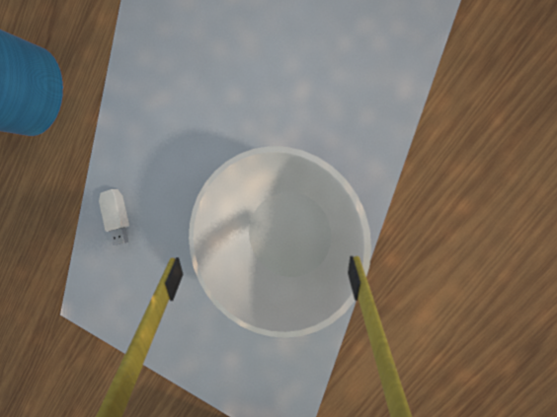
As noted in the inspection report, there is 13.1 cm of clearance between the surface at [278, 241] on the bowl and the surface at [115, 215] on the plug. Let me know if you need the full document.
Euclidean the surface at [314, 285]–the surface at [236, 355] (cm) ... 8.2
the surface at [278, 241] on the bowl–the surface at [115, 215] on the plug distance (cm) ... 13.1
